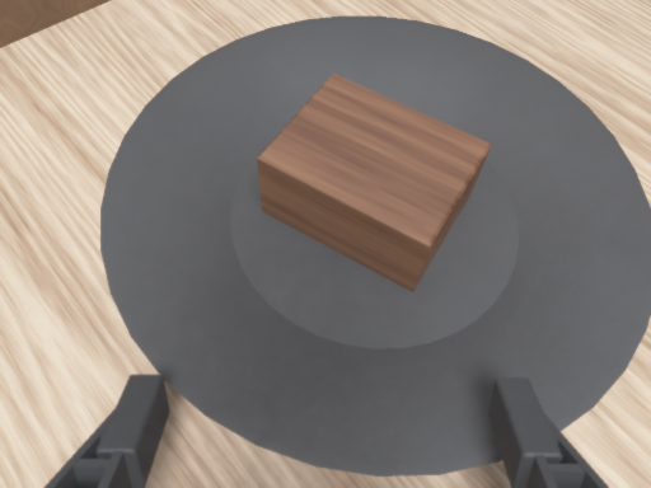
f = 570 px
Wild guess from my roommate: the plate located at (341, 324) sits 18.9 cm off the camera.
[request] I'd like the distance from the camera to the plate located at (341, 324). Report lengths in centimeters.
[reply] About 16 cm.
